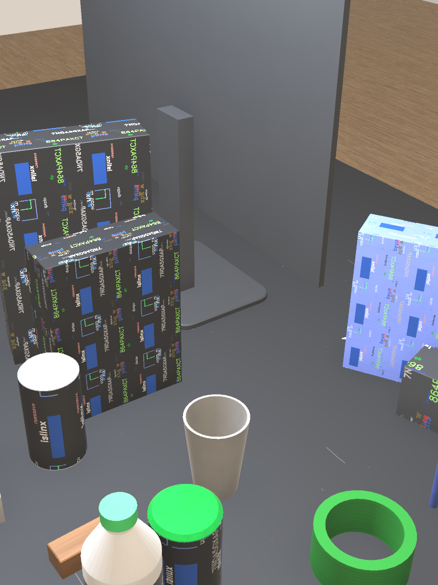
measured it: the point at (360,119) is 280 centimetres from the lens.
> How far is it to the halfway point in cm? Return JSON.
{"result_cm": 140}
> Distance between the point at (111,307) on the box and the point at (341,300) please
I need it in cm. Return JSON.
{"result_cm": 32}
